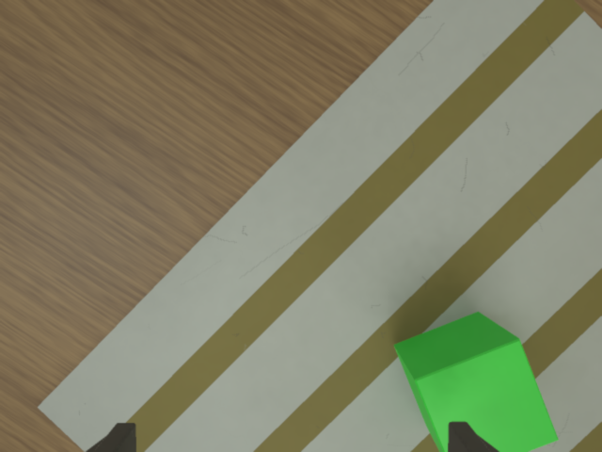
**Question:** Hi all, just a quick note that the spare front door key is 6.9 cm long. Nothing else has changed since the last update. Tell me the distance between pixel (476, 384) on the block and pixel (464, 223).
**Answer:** 6.9 cm

